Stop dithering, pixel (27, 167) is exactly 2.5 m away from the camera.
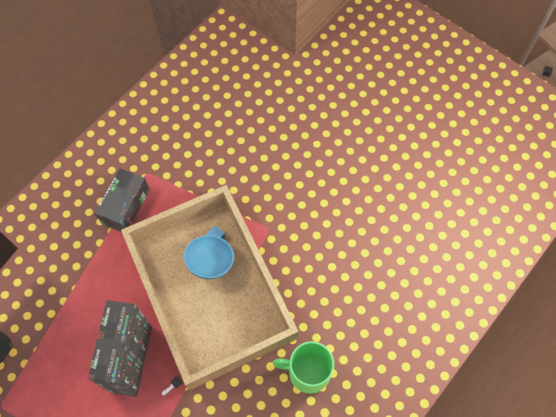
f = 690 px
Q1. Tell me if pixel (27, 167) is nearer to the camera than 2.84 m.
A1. yes

